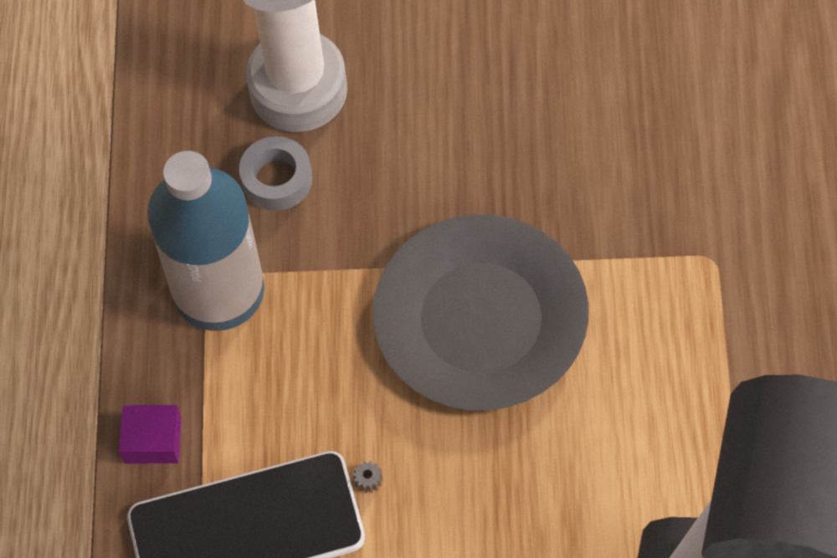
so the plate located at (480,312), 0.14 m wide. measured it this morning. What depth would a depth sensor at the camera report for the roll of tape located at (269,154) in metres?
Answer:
Approximately 1.5 m
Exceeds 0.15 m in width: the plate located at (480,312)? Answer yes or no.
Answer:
No
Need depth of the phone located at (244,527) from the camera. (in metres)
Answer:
Approximately 1.39 m
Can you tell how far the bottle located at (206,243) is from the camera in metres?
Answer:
Approximately 1.35 m
